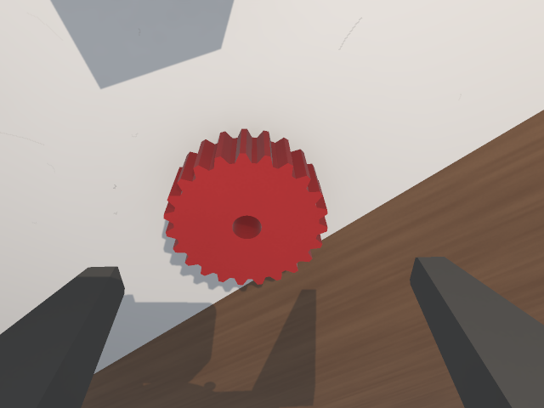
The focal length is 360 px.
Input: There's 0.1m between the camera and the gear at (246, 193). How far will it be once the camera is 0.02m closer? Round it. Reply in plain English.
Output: That comes to 0.08m.
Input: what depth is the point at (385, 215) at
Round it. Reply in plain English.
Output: The range from the camera to the point at (385, 215) is 0.13m.
